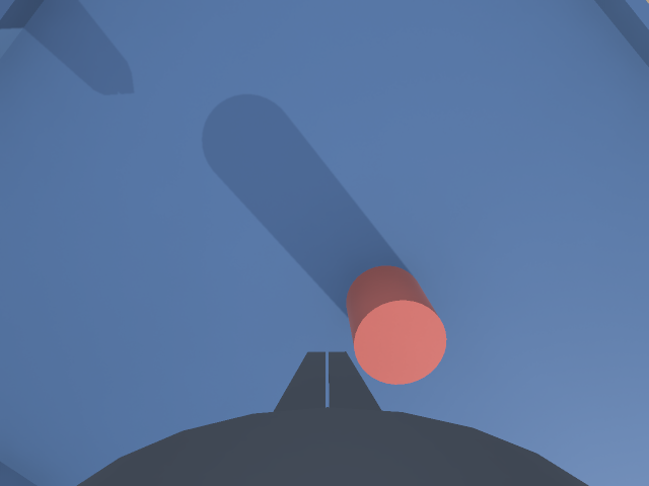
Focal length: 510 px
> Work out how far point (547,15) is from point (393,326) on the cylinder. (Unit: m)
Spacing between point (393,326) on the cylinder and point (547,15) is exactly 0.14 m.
0.14
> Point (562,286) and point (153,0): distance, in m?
0.216
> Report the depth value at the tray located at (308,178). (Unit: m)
0.22
